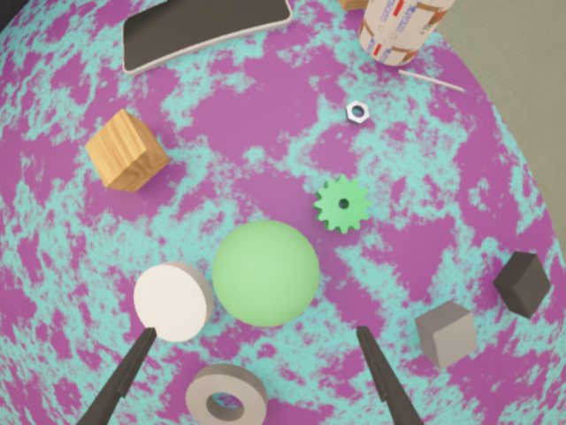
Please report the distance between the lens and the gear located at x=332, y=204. about 182 mm
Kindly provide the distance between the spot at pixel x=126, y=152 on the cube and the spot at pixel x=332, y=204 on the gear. about 144 mm
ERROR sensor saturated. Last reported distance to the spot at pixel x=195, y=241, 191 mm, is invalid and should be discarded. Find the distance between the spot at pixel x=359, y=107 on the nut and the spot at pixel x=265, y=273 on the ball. about 145 mm
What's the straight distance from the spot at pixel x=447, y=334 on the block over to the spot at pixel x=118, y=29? about 405 mm
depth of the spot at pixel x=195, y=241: about 208 mm
